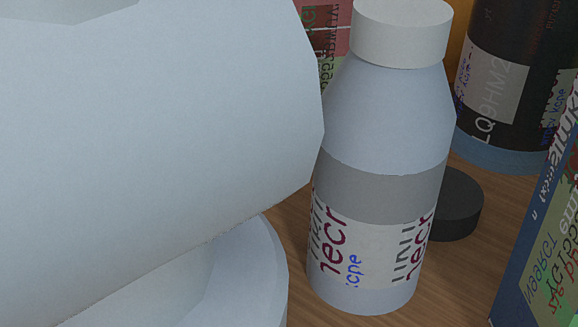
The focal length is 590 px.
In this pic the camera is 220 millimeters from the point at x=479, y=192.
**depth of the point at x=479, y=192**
220 millimeters.

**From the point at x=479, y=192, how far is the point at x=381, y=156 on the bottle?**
Approximately 86 millimeters.

